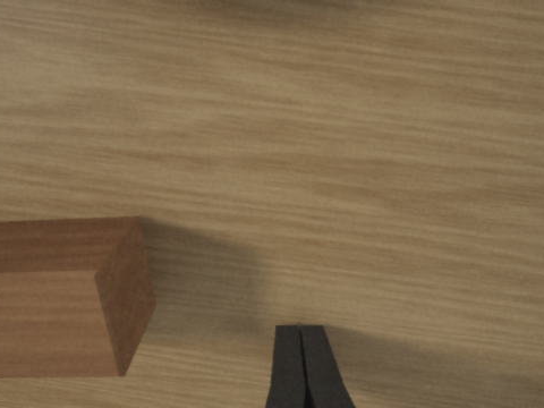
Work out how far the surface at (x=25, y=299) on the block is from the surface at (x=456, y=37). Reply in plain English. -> It comes to 0.109 m.
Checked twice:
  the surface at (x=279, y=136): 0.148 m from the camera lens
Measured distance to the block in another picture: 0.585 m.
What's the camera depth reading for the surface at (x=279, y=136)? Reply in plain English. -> 0.148 m, as you mentioned.
